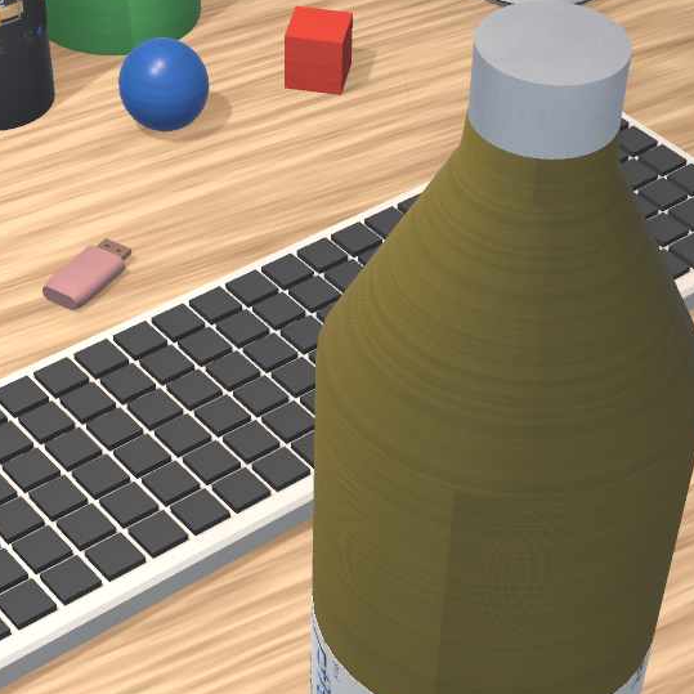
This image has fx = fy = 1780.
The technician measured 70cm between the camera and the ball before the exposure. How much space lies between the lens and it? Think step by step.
Depth = 70.0 cm (from the question)
No estimate is needed, so the answer is 70.0 cm.
